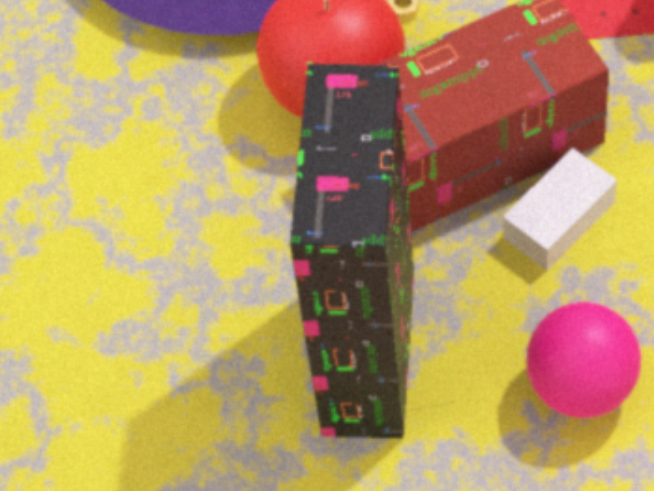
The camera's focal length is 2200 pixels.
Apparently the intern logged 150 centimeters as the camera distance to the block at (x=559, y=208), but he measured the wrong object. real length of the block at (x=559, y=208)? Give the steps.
Depth ≈ 113.4 cm
Opposite edges: (520, 248), (599, 169)
Span in the image = √((599 - 520)² + (248 - 169)²) = 112 px
True span = depth × span in the image / focal length = 113.4 × 112 / 2200 = 5.8 cm
